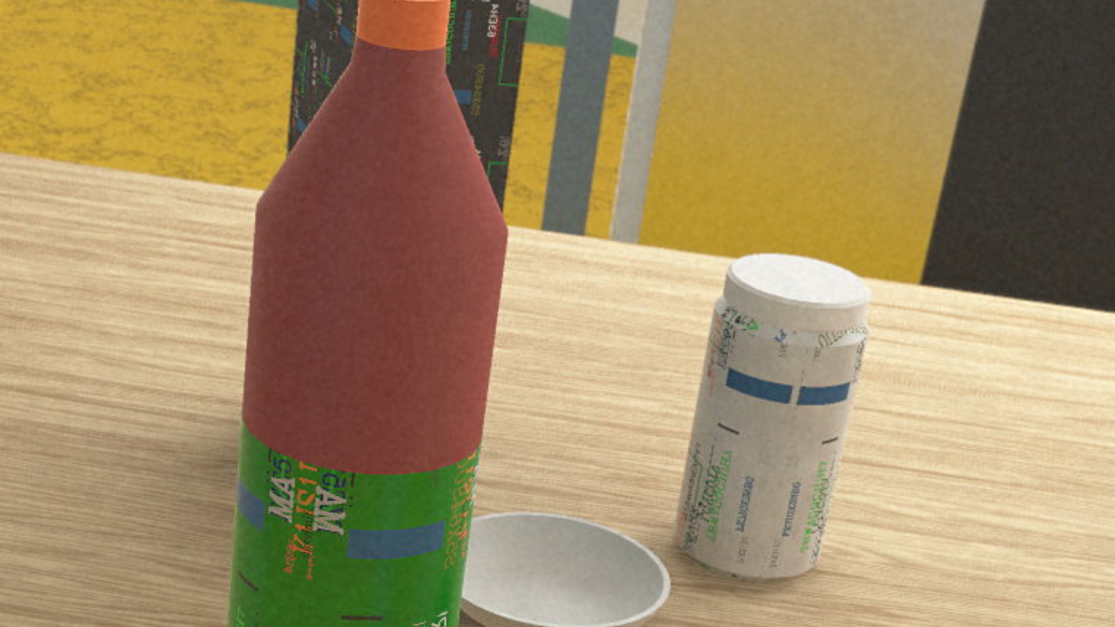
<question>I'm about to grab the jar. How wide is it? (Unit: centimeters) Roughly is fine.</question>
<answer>7 cm</answer>
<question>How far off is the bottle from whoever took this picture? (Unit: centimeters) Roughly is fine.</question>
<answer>66 cm</answer>
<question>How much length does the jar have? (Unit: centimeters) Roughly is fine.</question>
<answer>16 cm</answer>
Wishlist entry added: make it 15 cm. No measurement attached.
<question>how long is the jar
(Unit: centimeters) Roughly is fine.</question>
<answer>16 cm</answer>
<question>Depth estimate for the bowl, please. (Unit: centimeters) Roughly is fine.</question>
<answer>94 cm</answer>
